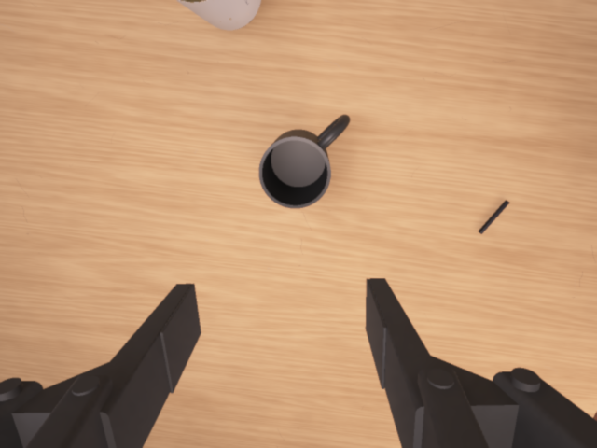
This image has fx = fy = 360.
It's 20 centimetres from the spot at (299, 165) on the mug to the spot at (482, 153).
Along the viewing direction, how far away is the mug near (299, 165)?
40.6 centimetres
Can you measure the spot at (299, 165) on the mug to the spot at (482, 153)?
20 centimetres
